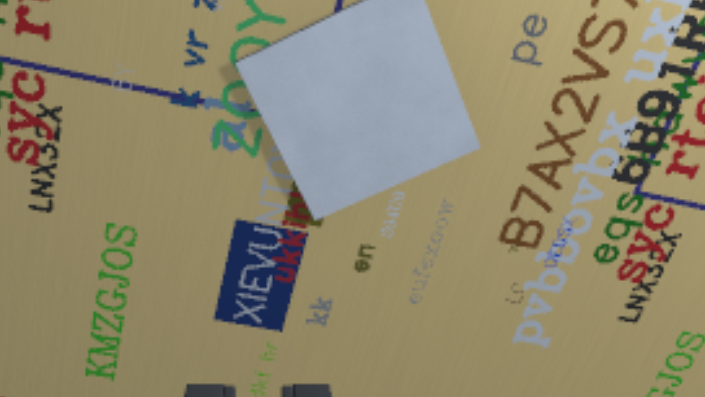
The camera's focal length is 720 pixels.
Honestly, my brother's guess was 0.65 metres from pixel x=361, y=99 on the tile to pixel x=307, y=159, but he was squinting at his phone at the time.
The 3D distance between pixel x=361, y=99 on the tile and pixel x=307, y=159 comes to 0.04 metres.
